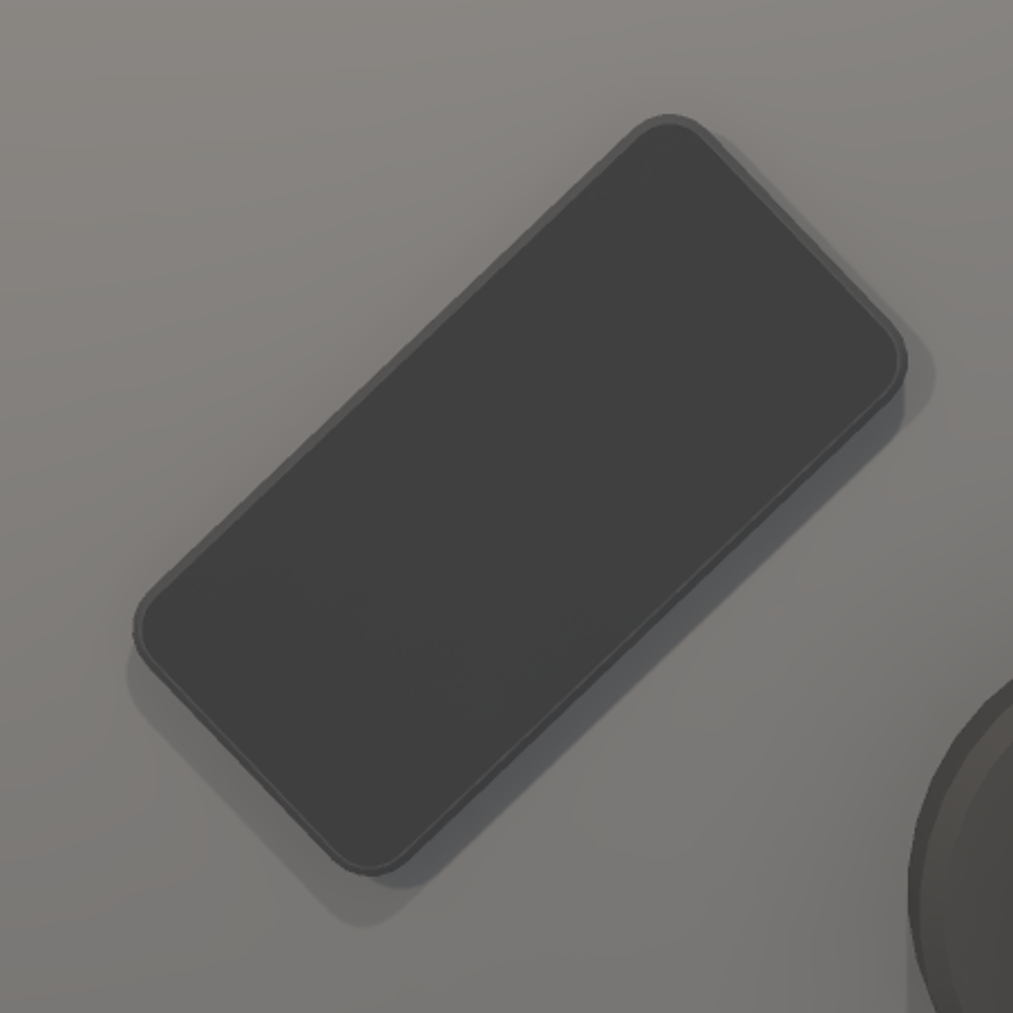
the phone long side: 142 mm.
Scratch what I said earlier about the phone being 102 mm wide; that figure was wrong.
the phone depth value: 498 mm.
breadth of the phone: 68 mm.
